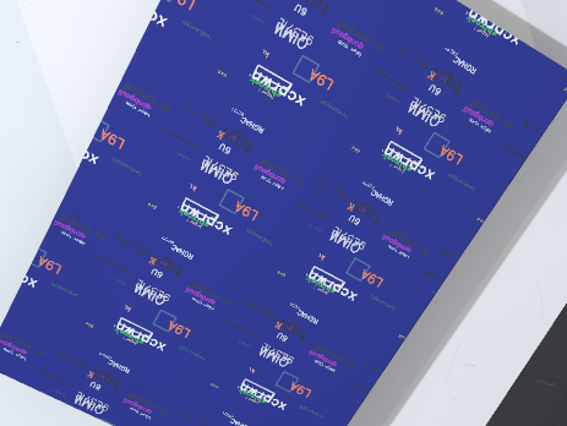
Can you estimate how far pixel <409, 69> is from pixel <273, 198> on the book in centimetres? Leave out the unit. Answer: 7.7
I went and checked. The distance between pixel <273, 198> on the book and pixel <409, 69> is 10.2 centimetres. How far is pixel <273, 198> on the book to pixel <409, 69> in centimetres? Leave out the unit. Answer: 10.2
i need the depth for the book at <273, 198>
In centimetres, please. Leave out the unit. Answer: 40.1
